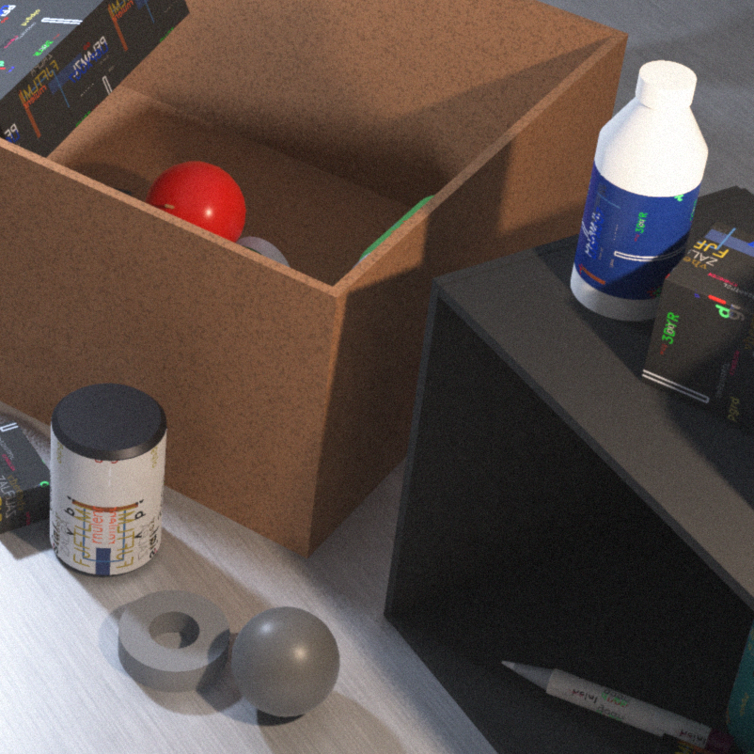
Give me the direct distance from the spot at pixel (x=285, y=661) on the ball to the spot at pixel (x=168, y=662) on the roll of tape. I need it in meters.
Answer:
Roughly 0.08 m.
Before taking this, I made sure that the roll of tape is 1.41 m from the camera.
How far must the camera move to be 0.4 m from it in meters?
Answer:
1.01 m.
